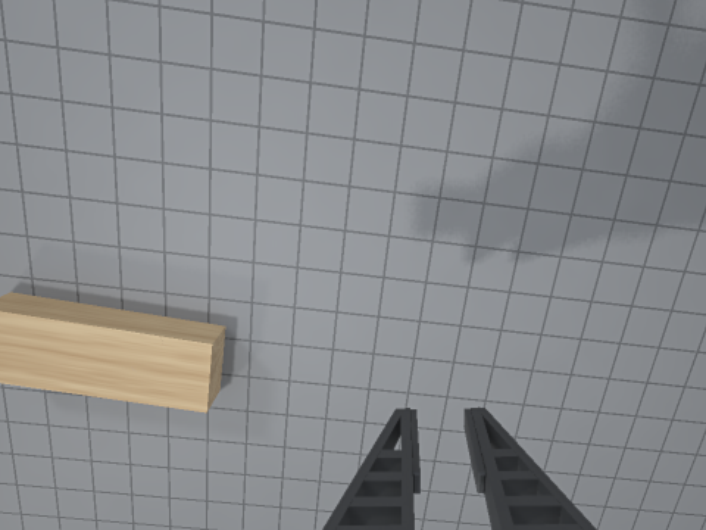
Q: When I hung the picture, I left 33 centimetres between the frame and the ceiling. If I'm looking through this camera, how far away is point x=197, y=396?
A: about 20.3 centimetres
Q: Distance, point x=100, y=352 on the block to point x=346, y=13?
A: about 16.5 centimetres
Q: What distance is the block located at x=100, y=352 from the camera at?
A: about 19.9 centimetres
